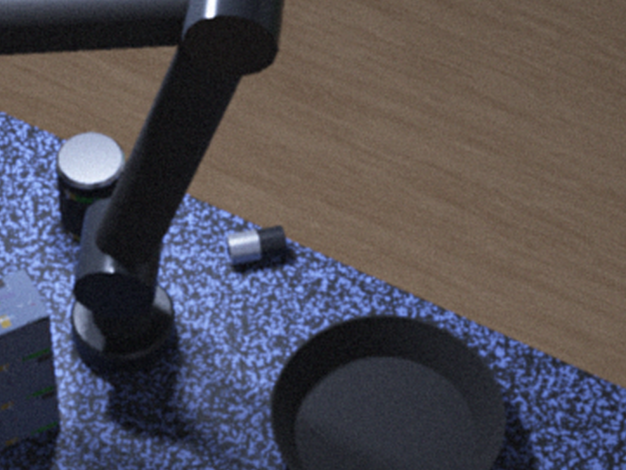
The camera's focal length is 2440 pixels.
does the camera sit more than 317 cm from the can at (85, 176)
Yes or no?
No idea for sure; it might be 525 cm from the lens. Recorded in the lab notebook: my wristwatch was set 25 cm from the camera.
no
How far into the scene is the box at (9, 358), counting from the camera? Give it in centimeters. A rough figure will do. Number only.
237
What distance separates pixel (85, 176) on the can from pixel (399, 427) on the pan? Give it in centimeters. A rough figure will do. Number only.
42
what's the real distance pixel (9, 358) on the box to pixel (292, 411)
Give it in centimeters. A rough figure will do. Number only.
32
